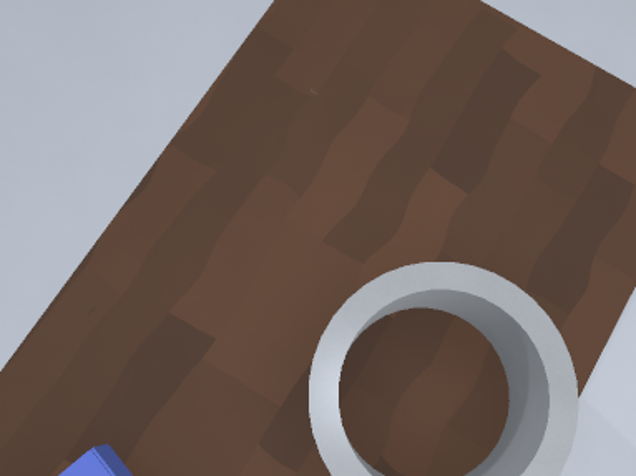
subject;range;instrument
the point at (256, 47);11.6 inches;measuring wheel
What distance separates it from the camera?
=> The point at (256, 47) is at a depth of 11.6 inches.
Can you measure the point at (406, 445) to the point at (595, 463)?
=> Going straight from the point at (406, 445) to the point at (595, 463) covers 3.3 inches.
